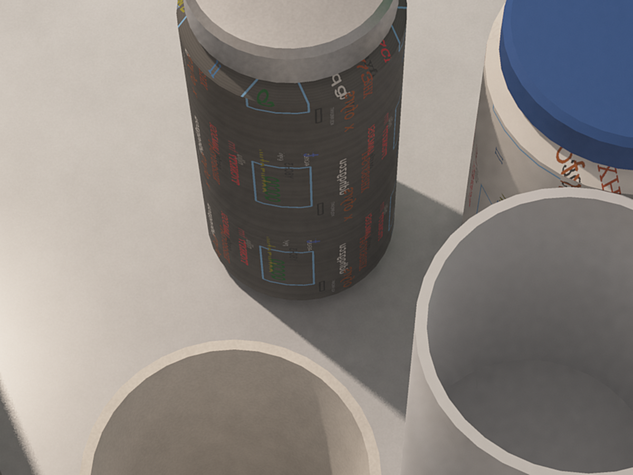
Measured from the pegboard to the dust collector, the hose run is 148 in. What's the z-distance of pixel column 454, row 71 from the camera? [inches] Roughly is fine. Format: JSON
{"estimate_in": 23}
